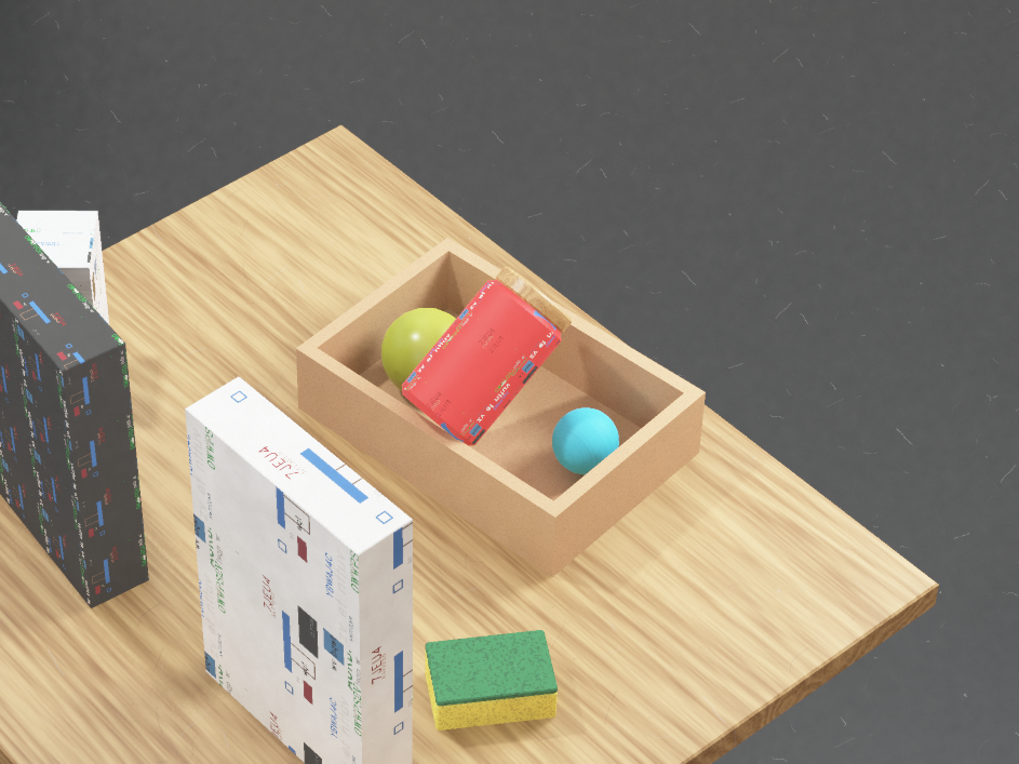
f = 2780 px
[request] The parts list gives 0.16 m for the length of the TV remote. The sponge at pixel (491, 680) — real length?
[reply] 0.1 m
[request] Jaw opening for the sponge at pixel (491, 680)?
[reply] 0.07 m
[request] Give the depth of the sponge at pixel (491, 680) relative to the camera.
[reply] 2.23 m
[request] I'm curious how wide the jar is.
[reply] 0.08 m
